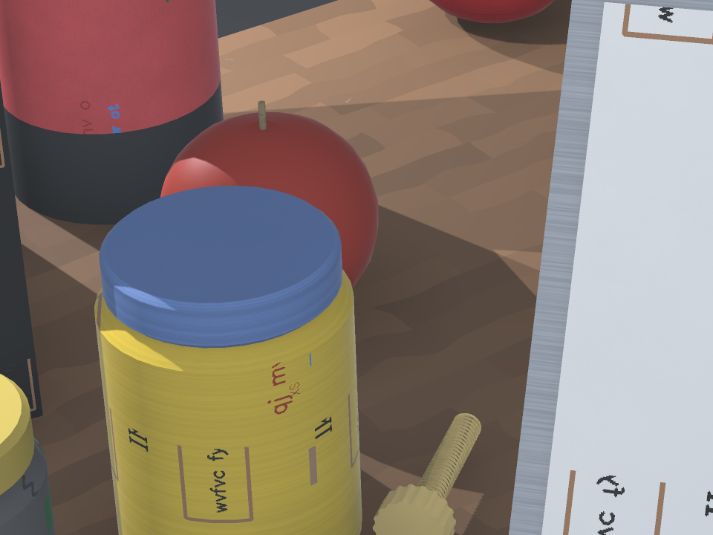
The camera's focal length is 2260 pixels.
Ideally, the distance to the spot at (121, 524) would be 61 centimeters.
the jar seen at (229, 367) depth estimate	63.3 centimeters
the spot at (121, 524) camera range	68.9 centimeters
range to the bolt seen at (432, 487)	70.4 centimeters
